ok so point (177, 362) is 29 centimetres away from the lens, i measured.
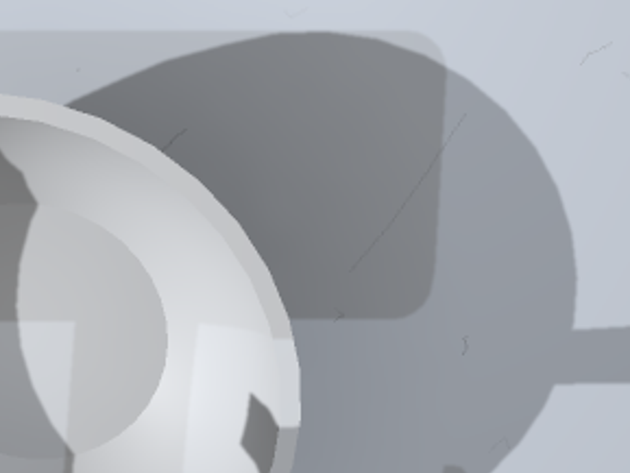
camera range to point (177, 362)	29 centimetres
